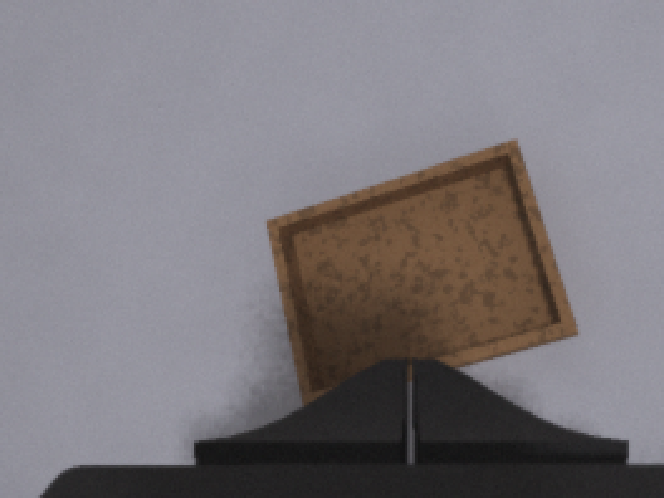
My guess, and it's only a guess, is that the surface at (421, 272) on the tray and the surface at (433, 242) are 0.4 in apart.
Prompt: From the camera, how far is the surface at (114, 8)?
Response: 14.7 in.

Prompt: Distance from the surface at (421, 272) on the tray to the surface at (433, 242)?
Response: 0.5 in.

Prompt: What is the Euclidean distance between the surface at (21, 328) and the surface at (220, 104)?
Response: 5.3 in.

